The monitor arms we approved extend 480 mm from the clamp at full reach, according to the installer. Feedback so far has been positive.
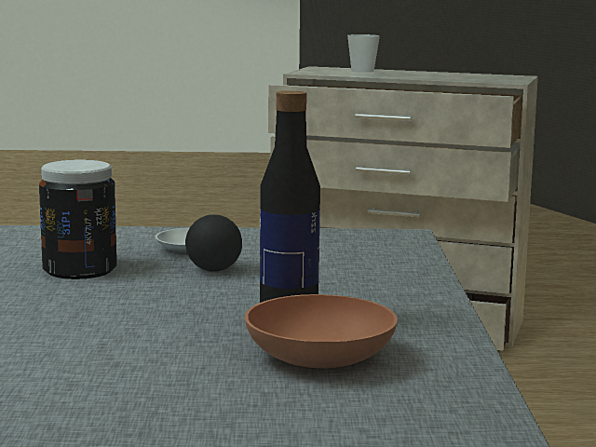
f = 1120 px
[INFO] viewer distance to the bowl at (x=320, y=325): 1085 mm.
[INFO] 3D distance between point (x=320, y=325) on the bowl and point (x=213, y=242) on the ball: 239 mm.
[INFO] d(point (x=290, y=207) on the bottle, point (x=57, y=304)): 282 mm.
